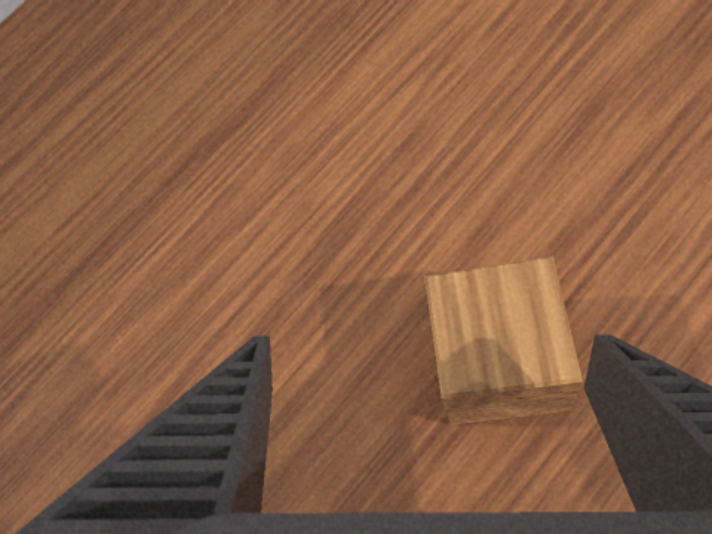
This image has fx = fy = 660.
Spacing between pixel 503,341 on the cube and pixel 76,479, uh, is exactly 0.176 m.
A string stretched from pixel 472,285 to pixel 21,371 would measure 0.2 m.
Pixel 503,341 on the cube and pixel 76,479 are 0.176 m apart.
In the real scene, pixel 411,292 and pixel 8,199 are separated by 0.212 m, point to point.
